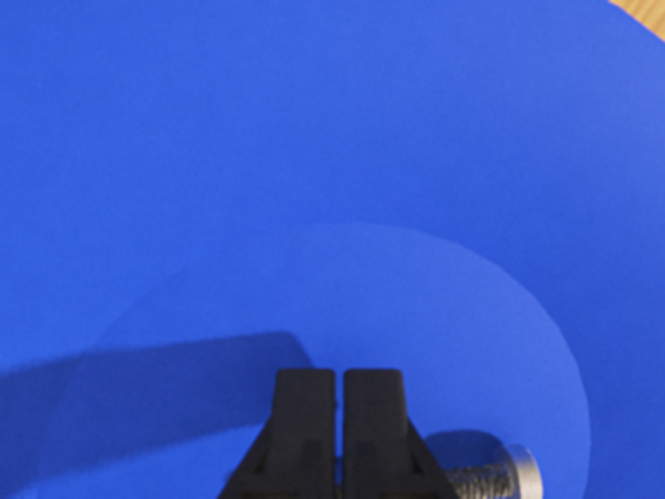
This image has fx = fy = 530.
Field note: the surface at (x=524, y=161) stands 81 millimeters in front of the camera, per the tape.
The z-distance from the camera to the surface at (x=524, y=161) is 81 millimeters.
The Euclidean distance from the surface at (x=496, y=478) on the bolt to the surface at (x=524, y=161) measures 55 millimeters.
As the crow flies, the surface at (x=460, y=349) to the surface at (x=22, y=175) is 72 millimeters.
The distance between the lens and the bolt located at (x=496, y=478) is 92 millimeters.
